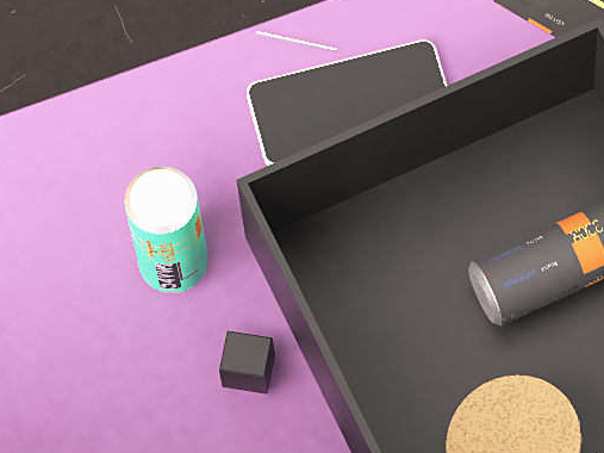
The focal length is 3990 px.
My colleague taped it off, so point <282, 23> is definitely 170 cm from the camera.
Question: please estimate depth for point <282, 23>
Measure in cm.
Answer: 170

